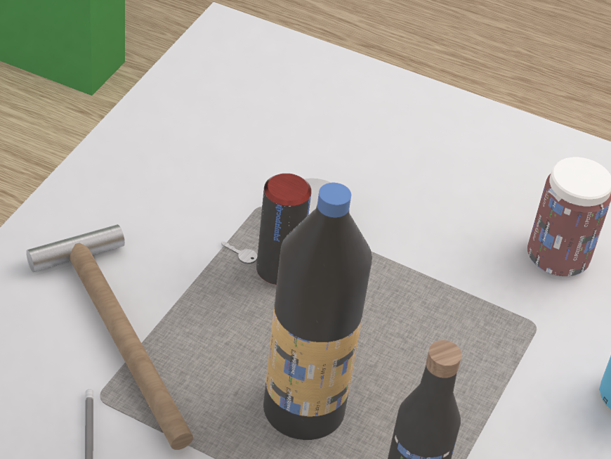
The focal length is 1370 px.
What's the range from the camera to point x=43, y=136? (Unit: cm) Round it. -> Roughly 276 cm from the viewpoint.
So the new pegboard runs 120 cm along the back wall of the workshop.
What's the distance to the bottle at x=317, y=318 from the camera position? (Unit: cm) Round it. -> About 131 cm.
